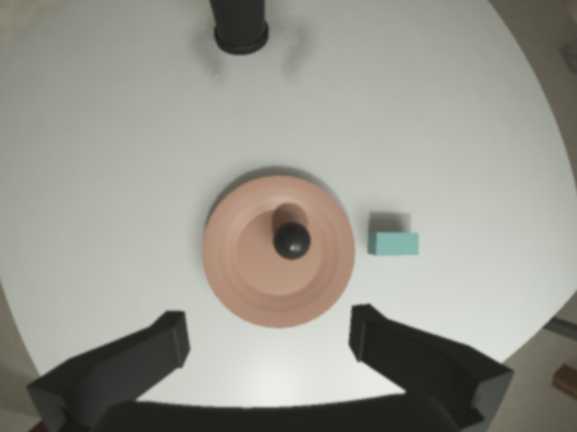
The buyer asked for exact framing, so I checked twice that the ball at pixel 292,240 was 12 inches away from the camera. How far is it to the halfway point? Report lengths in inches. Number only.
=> 6
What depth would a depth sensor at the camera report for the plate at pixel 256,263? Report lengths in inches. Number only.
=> 14
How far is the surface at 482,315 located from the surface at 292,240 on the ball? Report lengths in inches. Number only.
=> 14
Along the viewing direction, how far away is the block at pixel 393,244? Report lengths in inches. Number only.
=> 13
